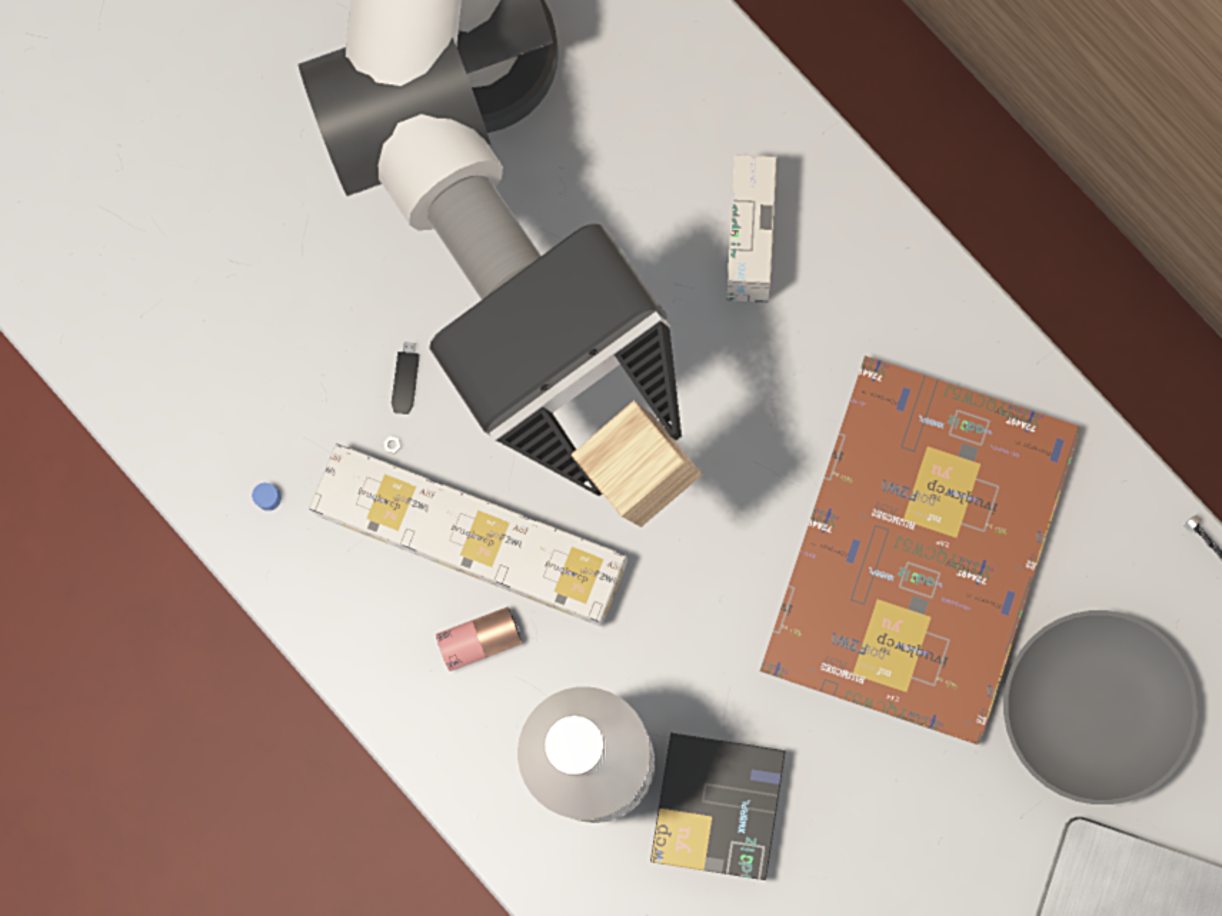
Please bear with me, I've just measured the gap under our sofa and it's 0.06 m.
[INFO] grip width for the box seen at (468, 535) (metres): 0.05
